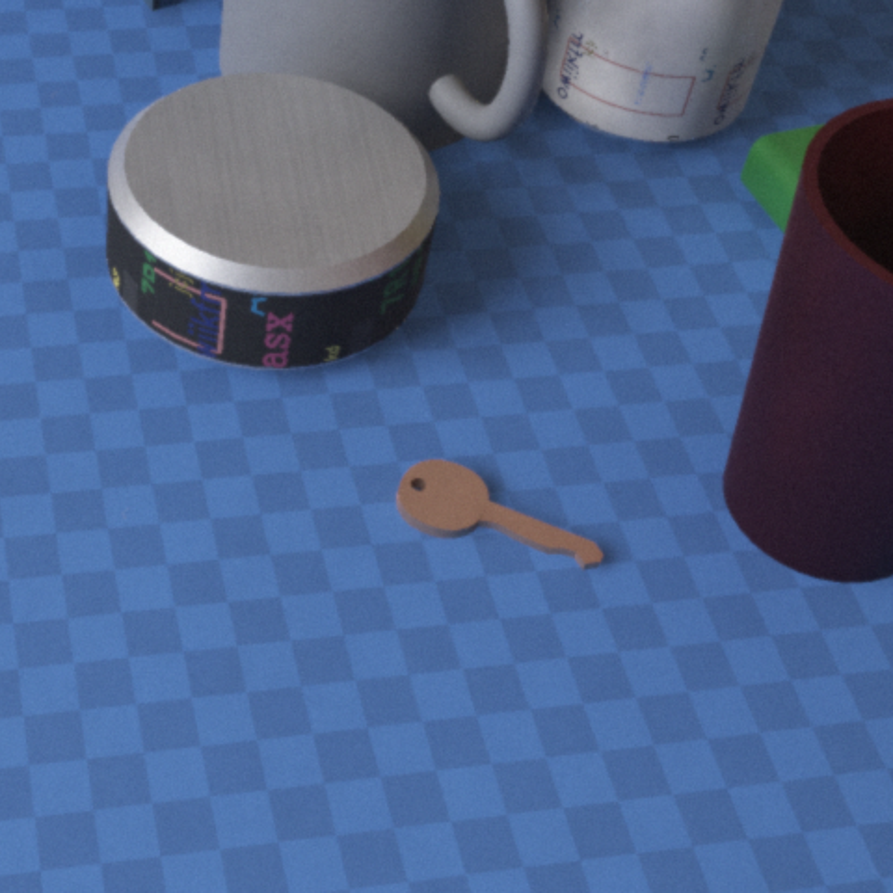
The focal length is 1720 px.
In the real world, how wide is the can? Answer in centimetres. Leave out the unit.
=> 8.2
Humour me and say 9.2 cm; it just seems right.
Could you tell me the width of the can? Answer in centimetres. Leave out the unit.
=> 8.2
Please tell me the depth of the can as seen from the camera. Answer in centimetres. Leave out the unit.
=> 42.3
